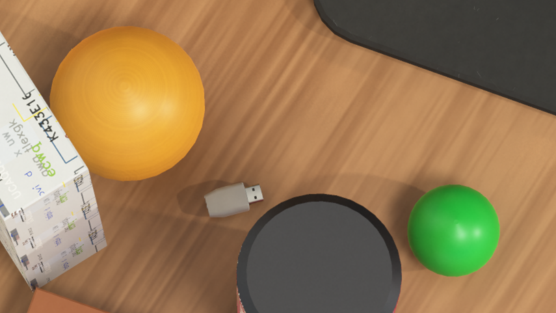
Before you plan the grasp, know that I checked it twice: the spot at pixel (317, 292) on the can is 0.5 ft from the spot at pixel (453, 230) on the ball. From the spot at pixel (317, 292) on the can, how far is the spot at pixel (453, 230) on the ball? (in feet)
0.5 ft
